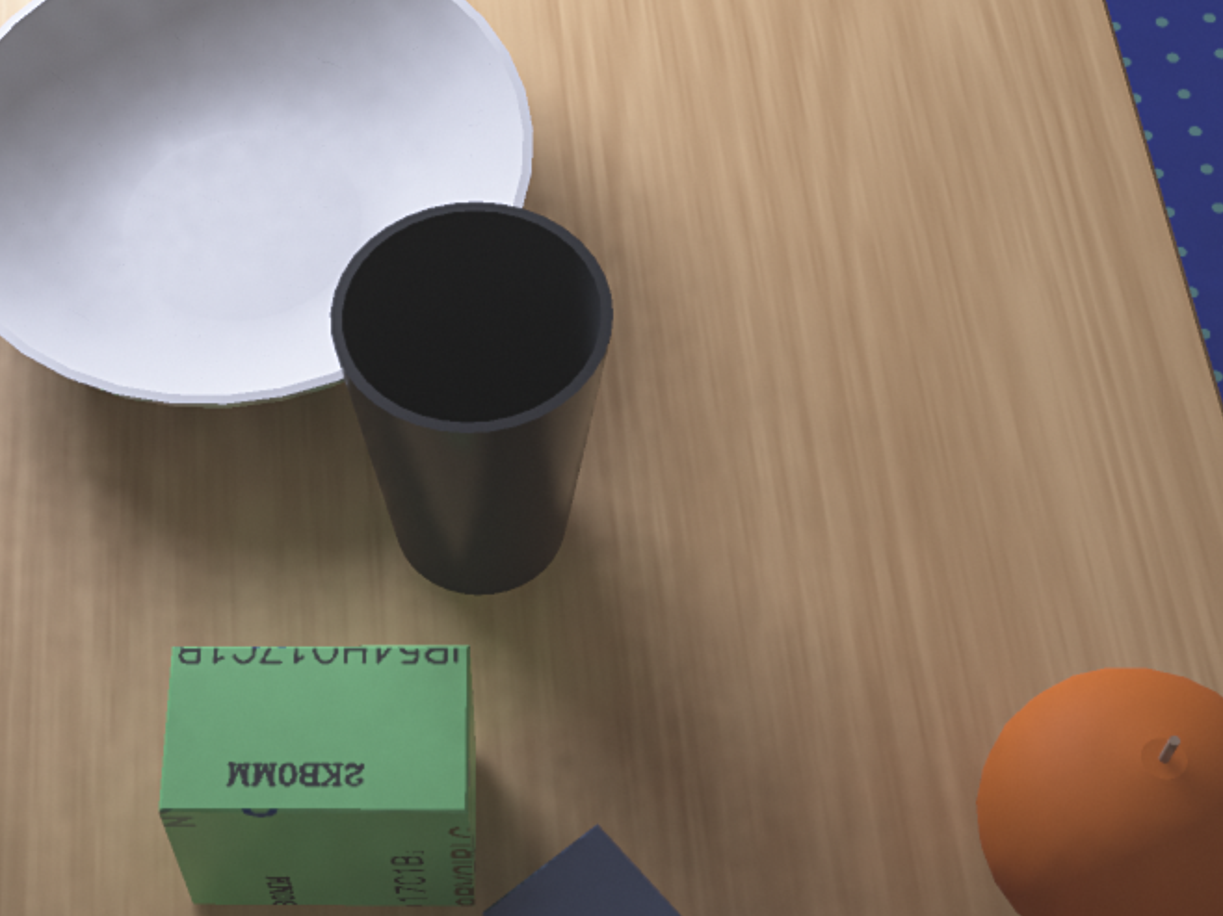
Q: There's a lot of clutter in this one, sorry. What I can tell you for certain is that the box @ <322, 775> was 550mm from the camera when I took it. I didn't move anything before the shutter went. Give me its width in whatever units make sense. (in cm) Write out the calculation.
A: Distance ≈ 55.0 cm (as stated)
Edge pixels: (162, 776), (474, 776)
Size in the image = 474 − 162 = 312 px
Focal length ≈ 2230 px
True size = distance × size in the image / focal length = 55.0 × 312 / 2230 = 7.7 cm
